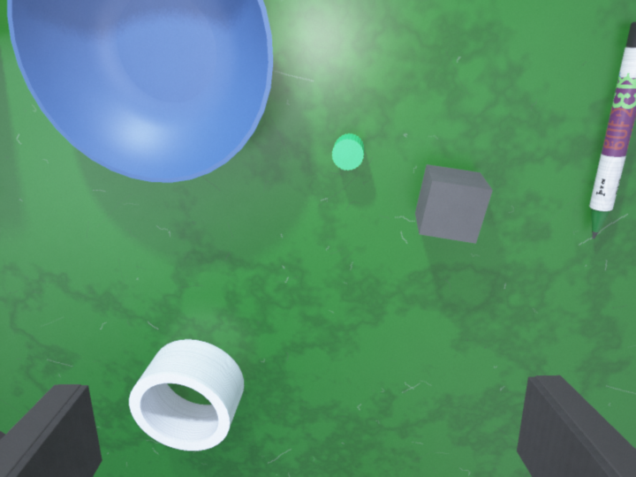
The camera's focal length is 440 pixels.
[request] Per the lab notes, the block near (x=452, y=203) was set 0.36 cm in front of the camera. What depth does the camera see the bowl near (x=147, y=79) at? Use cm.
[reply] 32.2 cm
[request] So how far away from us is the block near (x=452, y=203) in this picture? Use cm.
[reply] That 0.36 cm doesn't fit this picture. I'd estimate 29.6 cm.
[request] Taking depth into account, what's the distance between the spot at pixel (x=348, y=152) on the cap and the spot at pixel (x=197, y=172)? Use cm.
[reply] 10.7 cm
